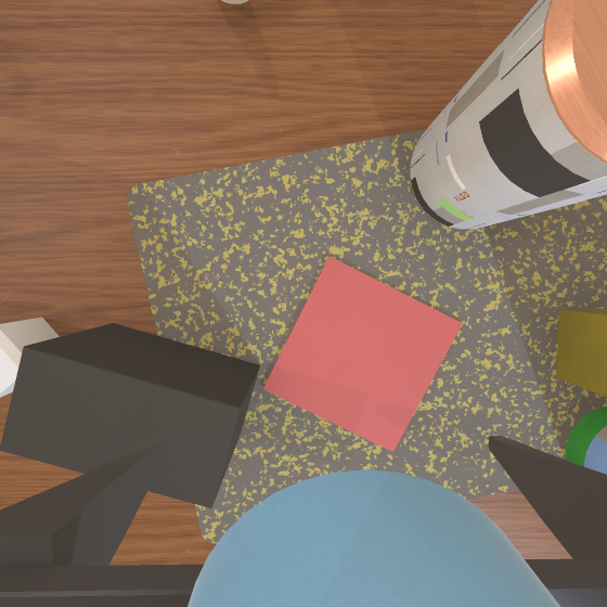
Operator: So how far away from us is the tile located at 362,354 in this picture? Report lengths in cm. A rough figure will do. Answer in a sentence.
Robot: It's 21 cm away.
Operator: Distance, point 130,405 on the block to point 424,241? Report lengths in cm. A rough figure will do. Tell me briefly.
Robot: Roughly 17 cm.
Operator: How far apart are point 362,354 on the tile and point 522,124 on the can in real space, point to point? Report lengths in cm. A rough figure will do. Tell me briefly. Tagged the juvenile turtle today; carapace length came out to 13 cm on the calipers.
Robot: 14 cm
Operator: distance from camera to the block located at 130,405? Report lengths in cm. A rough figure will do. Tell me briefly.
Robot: 15 cm or so.
